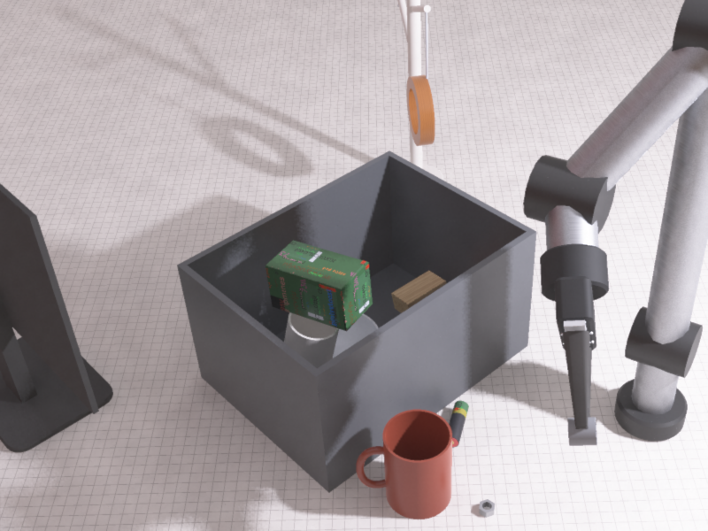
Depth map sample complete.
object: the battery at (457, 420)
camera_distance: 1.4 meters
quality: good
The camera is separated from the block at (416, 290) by 1.5 meters.
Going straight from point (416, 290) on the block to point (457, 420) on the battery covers 0.2 meters.
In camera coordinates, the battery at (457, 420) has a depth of 1.4 meters.
